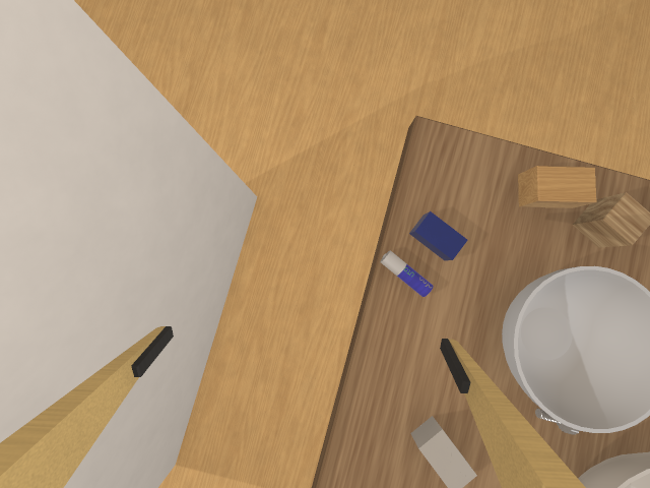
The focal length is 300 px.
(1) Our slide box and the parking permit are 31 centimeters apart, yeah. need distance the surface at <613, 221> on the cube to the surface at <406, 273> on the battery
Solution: 18 centimeters
